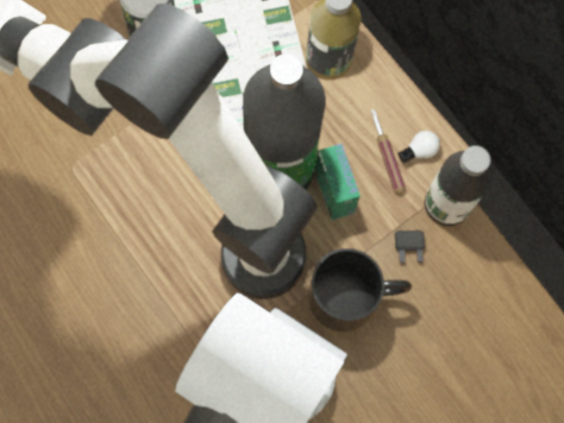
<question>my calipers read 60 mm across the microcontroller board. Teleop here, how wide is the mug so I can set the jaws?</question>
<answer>94 mm</answer>
